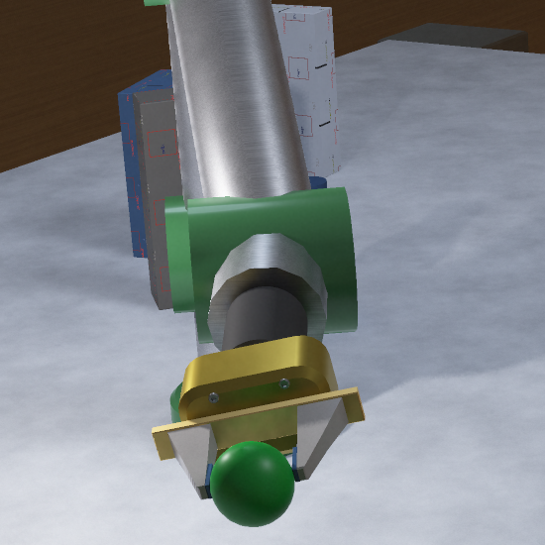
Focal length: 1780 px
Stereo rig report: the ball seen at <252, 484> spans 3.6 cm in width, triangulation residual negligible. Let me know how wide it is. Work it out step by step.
Actual size = 3.6 cm (as stated)
There's nothing to calculate: the width is 3.6 cm.
